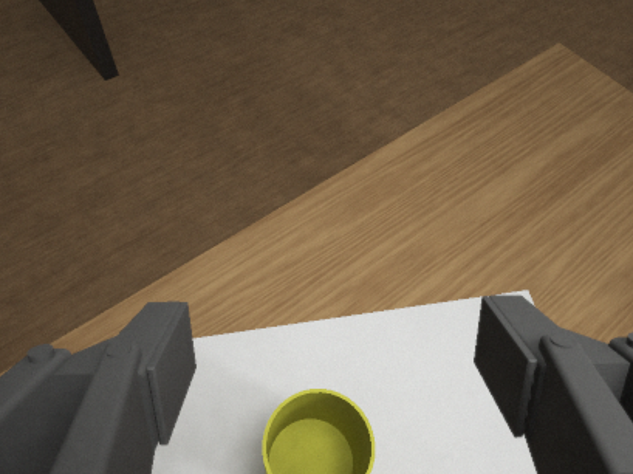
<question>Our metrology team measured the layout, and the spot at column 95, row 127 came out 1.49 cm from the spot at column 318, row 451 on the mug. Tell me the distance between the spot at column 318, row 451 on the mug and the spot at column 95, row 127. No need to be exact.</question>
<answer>1.49 cm can't be right. It looks like about 1.49 metres.</answer>
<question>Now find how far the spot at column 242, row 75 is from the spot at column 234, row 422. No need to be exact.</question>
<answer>Around 1.56 metres</answer>
